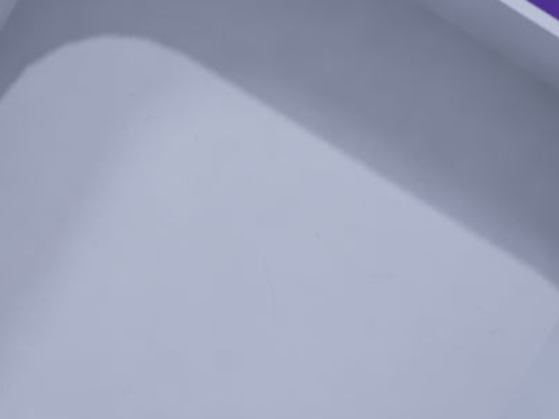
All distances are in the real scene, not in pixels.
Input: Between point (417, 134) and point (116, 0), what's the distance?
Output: 80 mm
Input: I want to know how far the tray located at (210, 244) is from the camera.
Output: 253 mm
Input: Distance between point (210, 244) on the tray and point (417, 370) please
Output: 60 mm
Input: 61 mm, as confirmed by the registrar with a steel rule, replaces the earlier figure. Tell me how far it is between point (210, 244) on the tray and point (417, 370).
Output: 61 mm
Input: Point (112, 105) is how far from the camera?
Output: 256 mm
